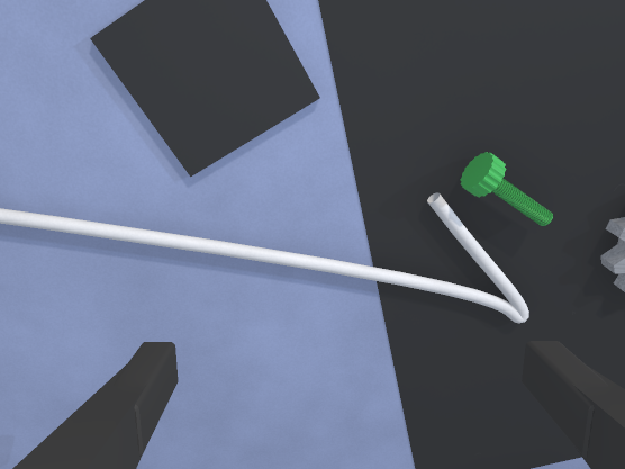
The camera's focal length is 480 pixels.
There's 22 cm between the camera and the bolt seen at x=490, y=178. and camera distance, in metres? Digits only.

0.22

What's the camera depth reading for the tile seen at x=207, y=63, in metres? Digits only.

0.202

